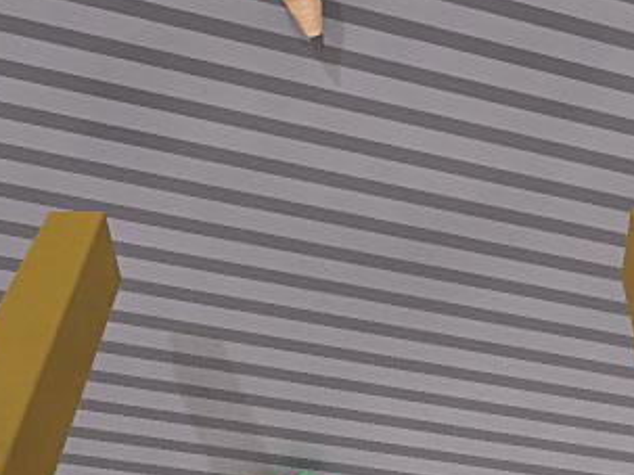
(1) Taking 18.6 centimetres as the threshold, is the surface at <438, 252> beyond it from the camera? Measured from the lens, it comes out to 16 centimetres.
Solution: No
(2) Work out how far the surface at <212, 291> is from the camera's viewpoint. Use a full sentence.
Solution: The distance between the lens and the surface at <212, 291> is 16.3 centimetres.
